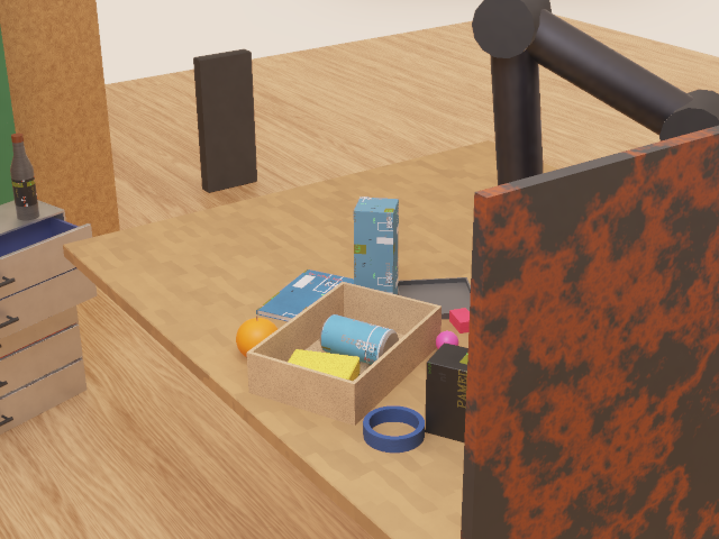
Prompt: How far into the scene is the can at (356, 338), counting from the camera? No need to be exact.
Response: 1.9 m.

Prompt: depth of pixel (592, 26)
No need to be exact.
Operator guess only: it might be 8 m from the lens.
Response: 7.5 m.

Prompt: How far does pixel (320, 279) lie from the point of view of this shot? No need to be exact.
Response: 2.2 m.

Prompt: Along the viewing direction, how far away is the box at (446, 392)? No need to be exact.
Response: 1.7 m.

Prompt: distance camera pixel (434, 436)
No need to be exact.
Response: 1.7 m.

